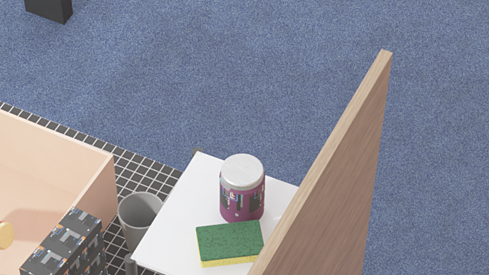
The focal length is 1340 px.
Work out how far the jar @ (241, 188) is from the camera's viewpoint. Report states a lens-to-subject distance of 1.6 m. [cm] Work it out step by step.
Distance = 160.0 cm (your figure)
There's nothing to calculate: the depth is 160.0 cm.
